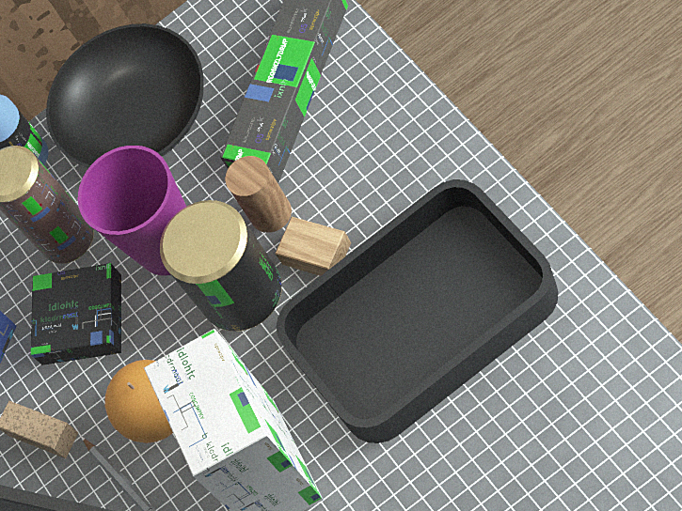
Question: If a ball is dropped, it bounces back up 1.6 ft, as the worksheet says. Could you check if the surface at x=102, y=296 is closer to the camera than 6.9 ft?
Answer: yes

